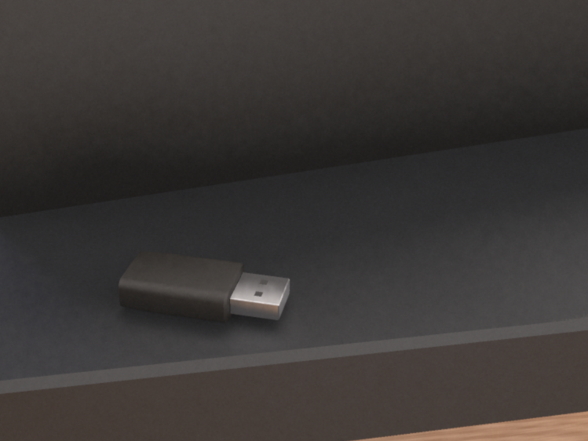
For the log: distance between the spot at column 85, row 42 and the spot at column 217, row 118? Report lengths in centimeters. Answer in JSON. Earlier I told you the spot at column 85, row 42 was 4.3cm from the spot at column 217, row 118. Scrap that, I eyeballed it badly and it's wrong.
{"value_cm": 4.5}

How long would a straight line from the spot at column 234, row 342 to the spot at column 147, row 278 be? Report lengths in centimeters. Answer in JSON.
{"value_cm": 2.7}

